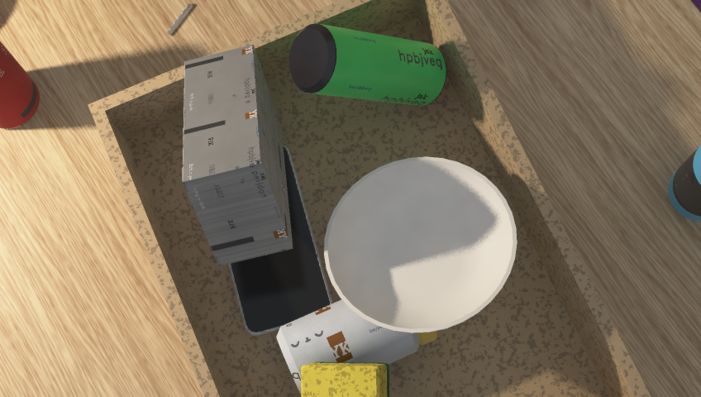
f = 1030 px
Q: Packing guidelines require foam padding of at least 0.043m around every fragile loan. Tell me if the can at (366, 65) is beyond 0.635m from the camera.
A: Yes
